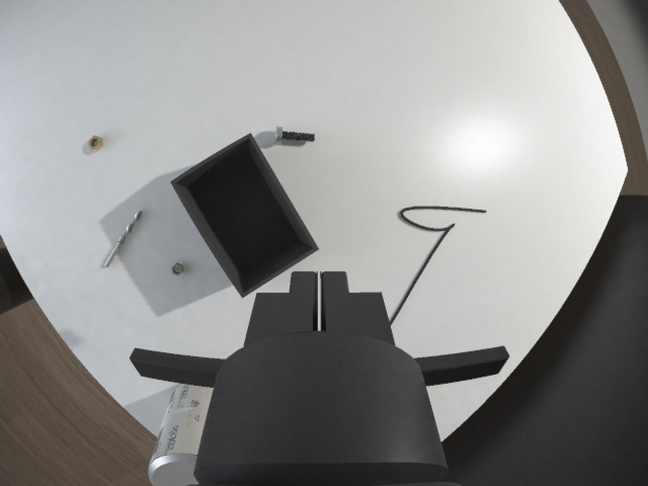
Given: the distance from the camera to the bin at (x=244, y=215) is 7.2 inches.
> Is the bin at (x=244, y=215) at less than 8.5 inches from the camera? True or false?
True.
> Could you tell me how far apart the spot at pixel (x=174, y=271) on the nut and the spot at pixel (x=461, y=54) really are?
12.2 inches.
